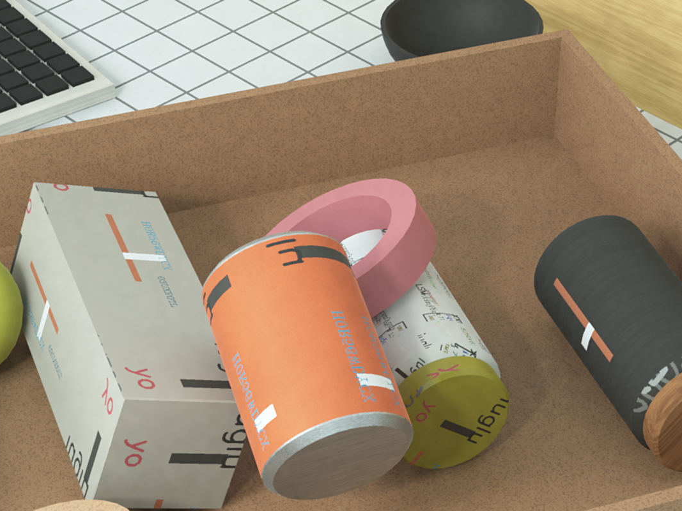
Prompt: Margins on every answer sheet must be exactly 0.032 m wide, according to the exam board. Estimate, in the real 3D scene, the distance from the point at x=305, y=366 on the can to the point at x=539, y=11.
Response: 0.72 m

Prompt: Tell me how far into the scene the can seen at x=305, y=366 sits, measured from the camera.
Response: 0.929 m

